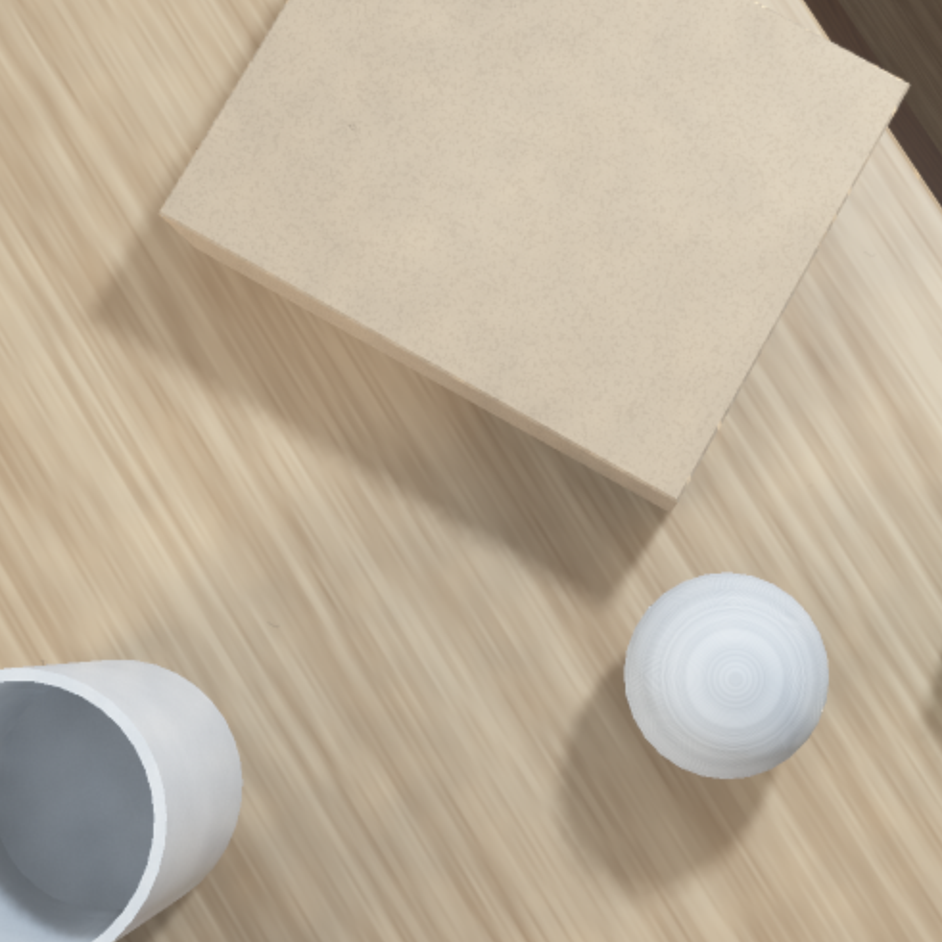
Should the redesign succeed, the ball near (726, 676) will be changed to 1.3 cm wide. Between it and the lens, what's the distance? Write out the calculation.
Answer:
Physical span: about 5.4 cm
Edges: (655, 604), (798, 748)
Span in the image = sqrt((798 - 655)^2 + (748 - 604)^2) = 203 px
Focal length: about 1470 px
Depth = focal length * physical span / span in the image = 1470 * 5.4 / 203 = 39.1 cm
